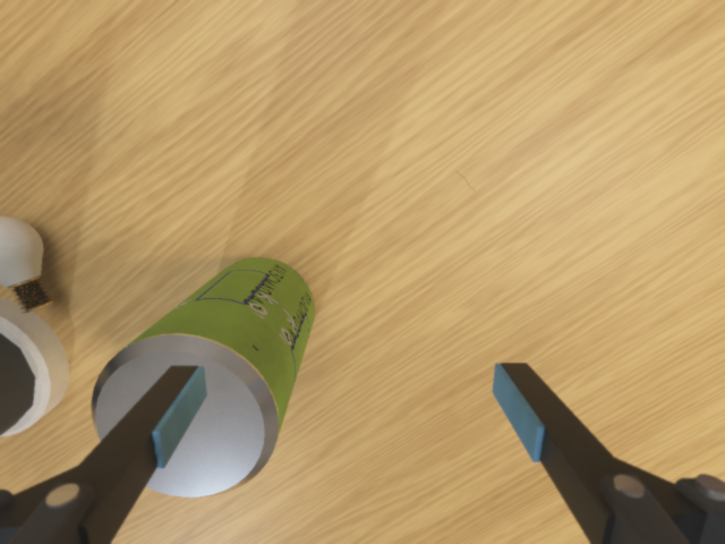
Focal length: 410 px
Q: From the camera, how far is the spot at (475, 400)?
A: approx. 0.278 m
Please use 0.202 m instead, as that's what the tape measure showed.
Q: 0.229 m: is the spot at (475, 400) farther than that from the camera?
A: no
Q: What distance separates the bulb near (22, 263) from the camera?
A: approx. 0.166 m
